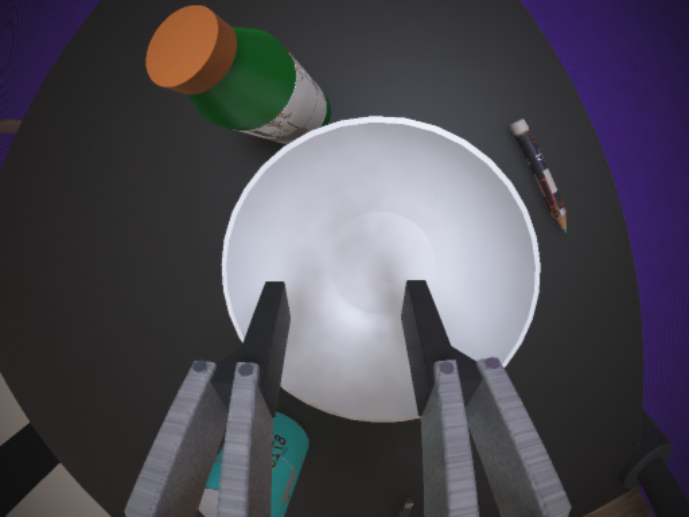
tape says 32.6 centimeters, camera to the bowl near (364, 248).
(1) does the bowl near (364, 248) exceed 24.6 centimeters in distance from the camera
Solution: yes
